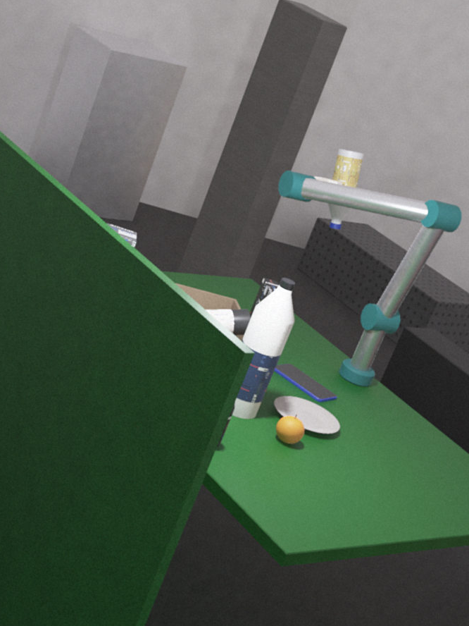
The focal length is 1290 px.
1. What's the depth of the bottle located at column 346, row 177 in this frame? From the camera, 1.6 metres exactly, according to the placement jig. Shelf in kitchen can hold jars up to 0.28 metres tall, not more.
1.6 metres.
